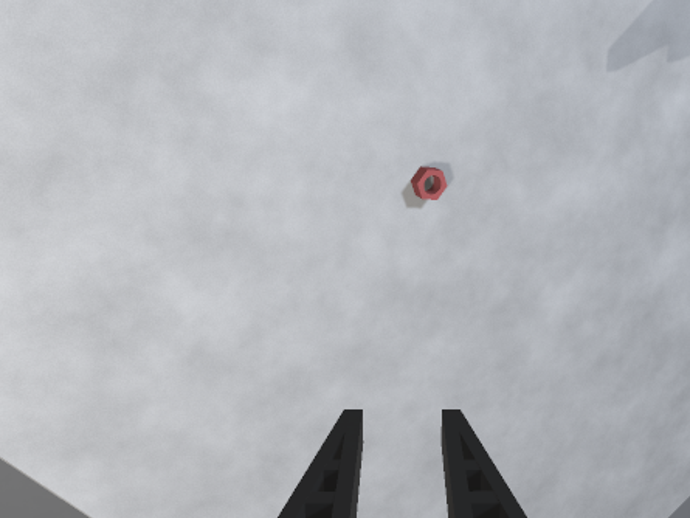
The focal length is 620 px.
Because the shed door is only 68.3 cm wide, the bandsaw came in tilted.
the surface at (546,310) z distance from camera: 48.1 cm
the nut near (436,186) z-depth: 40.2 cm
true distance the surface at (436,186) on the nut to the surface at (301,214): 9 cm
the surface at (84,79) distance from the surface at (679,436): 60.8 cm
